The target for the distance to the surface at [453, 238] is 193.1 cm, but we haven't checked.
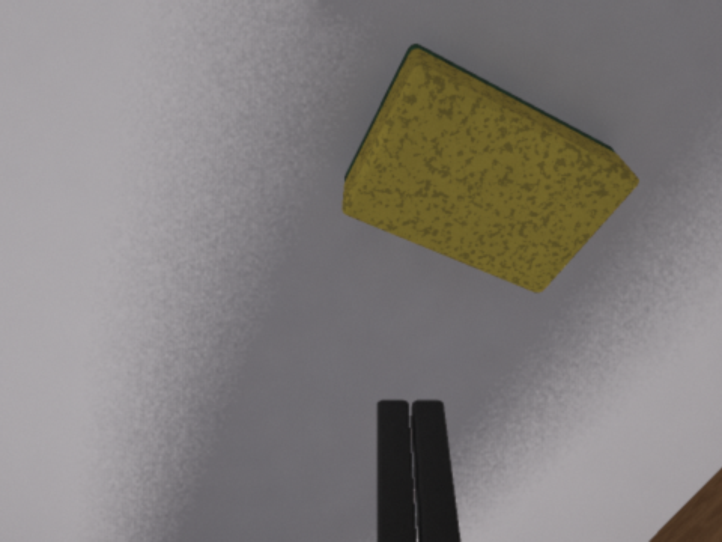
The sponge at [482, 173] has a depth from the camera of 18 cm.
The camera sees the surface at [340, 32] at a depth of 18 cm.
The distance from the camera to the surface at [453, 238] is 19.7 cm.
